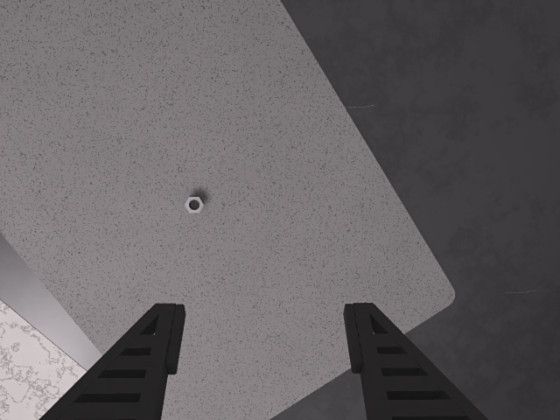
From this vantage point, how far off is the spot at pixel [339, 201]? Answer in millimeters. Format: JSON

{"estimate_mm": 380}

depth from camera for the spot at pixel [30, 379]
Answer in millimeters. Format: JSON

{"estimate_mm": 1188}

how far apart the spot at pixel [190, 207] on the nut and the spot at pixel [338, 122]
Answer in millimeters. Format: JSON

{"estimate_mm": 133}

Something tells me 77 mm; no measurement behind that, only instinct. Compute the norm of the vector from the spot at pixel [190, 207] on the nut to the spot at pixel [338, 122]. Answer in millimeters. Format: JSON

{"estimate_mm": 133}

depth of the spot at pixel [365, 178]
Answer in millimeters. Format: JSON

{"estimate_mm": 378}

